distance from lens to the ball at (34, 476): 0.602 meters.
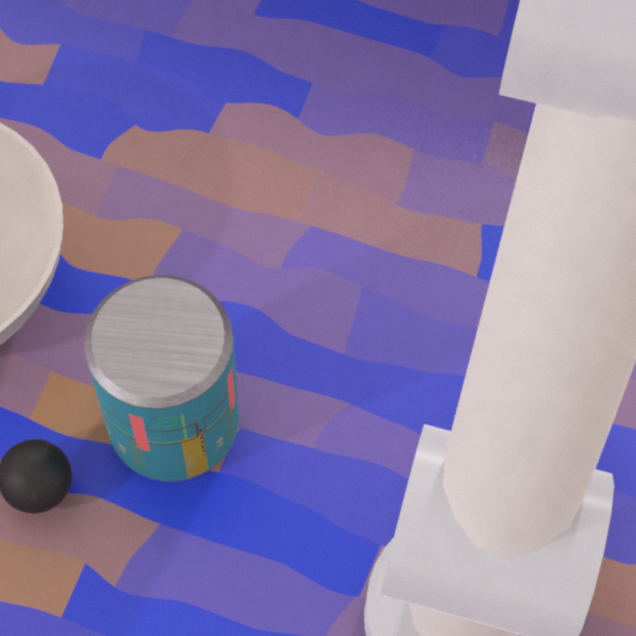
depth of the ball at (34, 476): 0.602 meters
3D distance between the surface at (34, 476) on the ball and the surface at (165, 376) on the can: 0.085 meters
